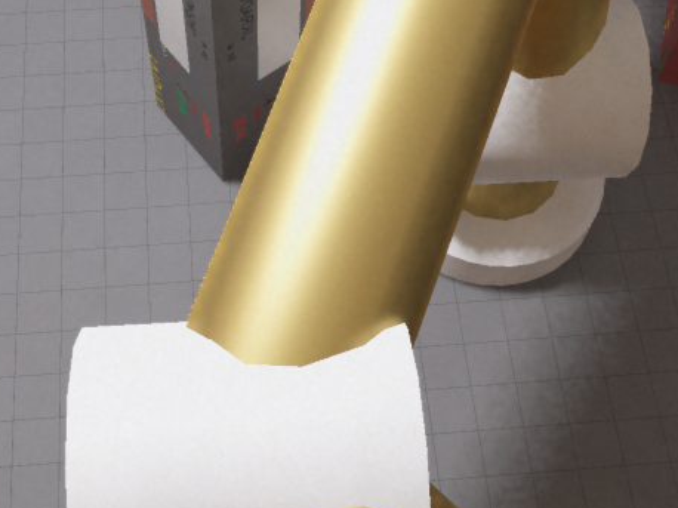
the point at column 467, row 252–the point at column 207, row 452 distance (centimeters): 35.1
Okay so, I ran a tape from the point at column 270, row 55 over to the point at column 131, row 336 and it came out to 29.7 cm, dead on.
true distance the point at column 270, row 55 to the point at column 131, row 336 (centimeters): 29.7
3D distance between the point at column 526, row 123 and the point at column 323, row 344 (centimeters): 25.6
